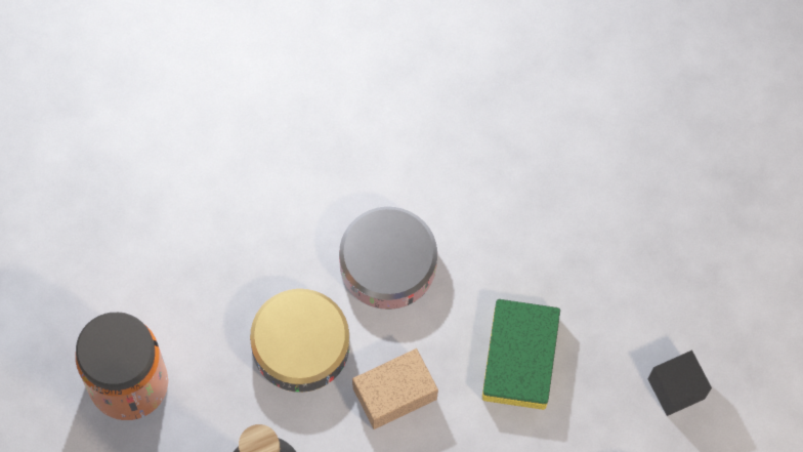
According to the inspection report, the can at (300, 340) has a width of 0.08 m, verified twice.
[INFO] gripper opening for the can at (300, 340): 0.08 m.
